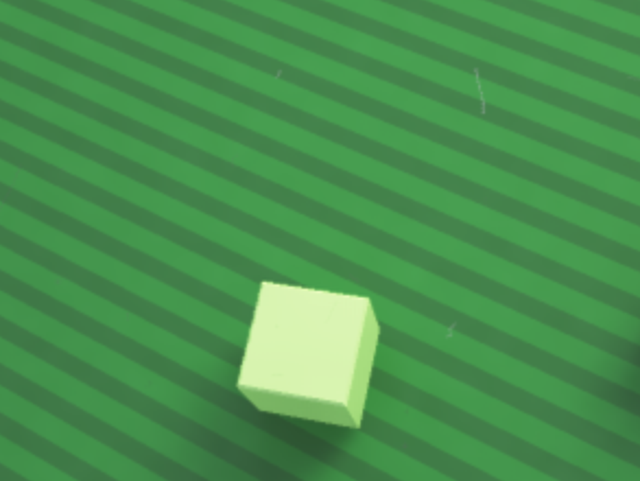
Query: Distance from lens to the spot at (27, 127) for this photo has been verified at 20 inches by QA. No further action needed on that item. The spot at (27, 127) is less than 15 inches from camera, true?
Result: no
